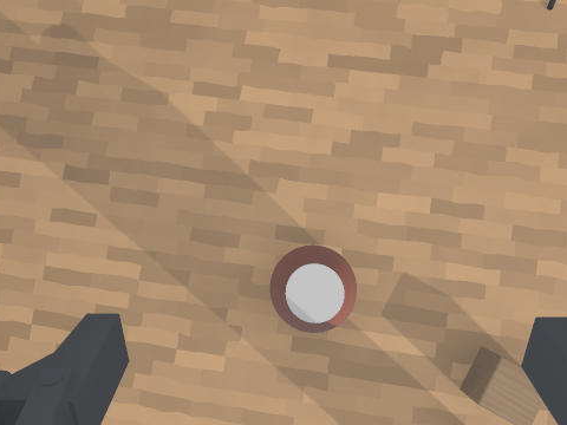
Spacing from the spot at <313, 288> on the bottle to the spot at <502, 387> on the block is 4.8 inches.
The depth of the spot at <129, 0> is 11 inches.
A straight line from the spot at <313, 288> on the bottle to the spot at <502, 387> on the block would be 4.8 inches long.
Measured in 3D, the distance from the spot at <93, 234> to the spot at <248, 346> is 4.5 inches.
